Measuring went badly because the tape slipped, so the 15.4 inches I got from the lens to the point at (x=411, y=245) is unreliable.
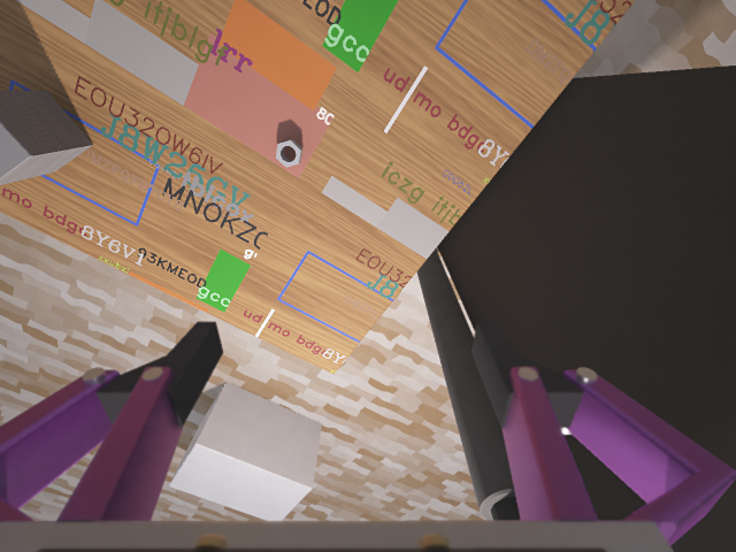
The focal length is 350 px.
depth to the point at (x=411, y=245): 13.3 inches
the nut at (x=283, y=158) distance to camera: 11.6 inches
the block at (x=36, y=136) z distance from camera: 9.9 inches
